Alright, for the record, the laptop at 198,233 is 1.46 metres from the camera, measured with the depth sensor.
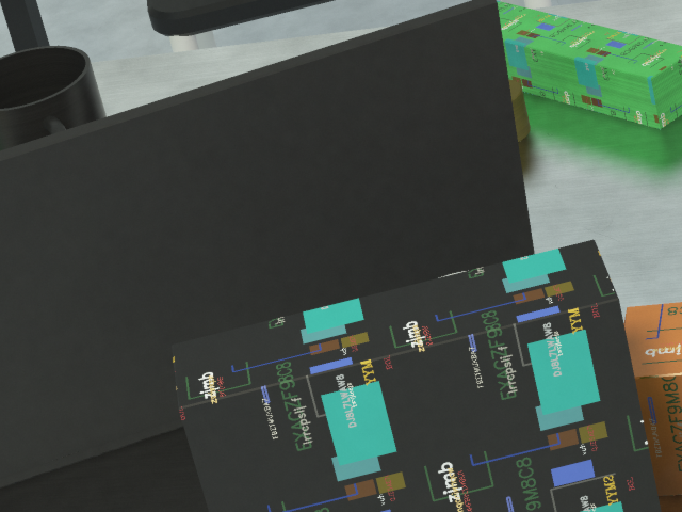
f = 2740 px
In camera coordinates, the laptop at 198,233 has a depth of 1.46 metres.
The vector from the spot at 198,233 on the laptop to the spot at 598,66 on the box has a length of 0.38 metres.
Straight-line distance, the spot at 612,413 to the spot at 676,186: 0.4 metres.
